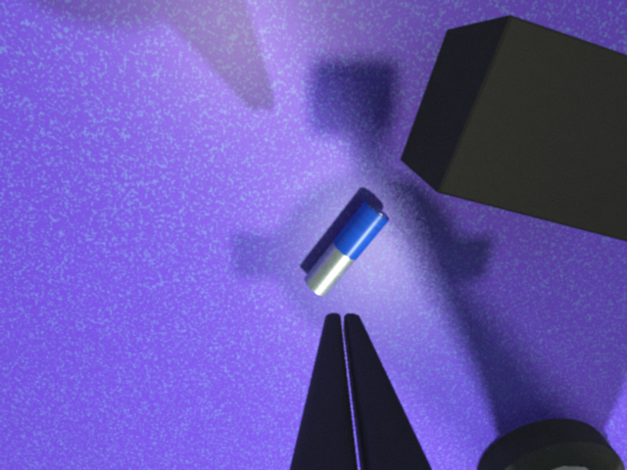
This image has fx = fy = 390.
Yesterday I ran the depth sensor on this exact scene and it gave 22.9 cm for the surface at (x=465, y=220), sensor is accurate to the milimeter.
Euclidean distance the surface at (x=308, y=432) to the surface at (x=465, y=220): 18 cm
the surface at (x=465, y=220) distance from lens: 22.9 cm
